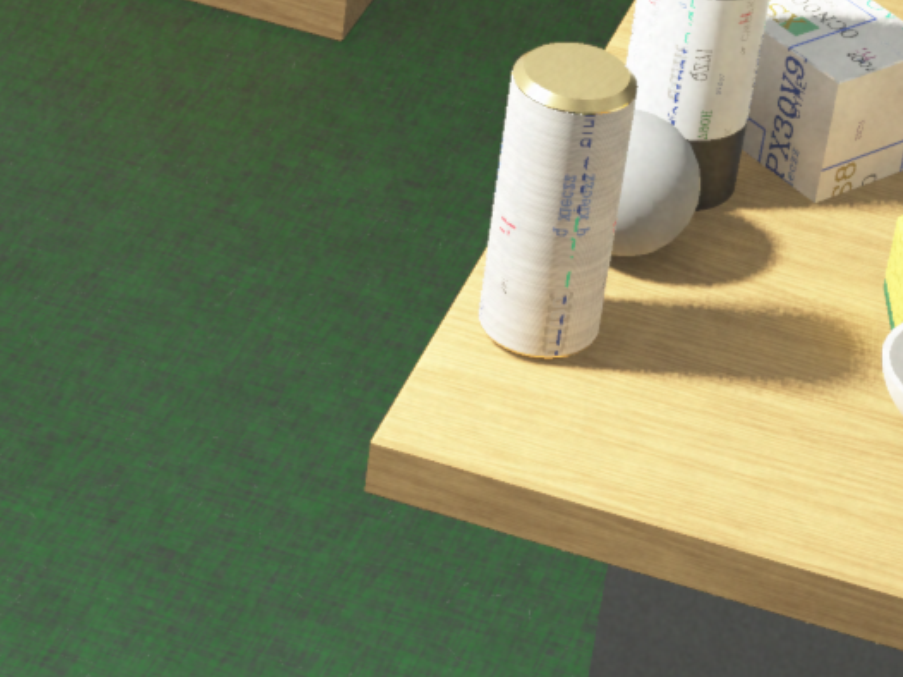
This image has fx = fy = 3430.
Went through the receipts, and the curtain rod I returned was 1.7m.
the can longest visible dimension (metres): 0.14
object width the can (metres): 0.05
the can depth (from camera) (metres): 1.44
